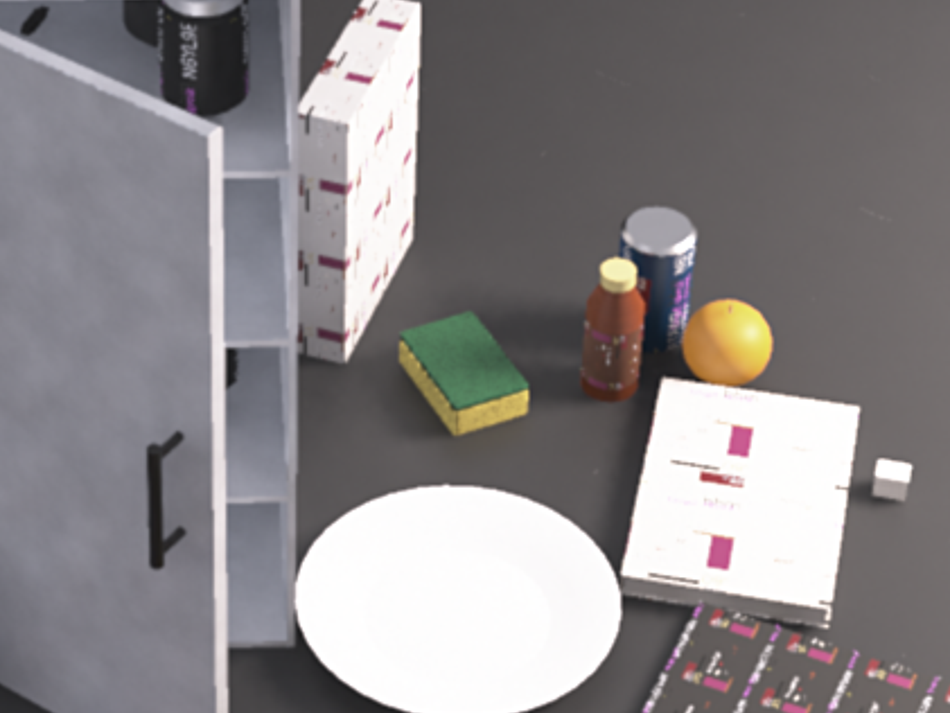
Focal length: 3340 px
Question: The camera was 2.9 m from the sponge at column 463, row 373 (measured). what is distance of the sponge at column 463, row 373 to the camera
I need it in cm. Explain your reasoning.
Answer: Distance = 290.0 cm (as stated)
There's nothing to calculate: the depth is 290.0 cm.
